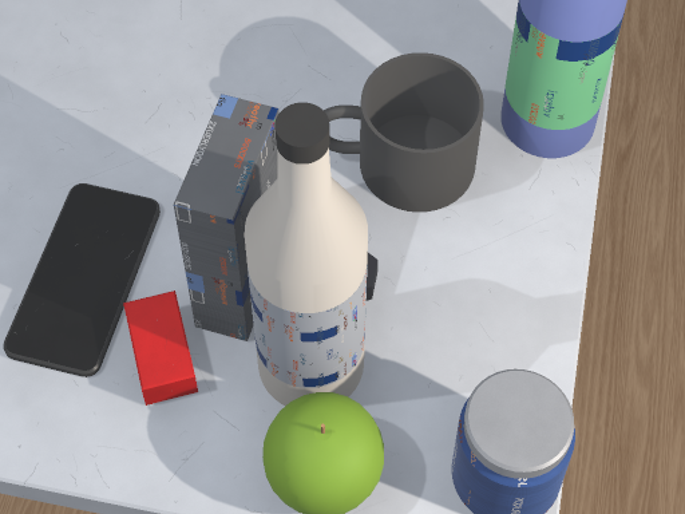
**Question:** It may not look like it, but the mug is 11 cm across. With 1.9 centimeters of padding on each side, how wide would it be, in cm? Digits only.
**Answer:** 14.8

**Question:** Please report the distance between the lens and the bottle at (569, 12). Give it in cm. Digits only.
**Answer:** 96.9

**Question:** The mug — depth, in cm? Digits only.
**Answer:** 112.6

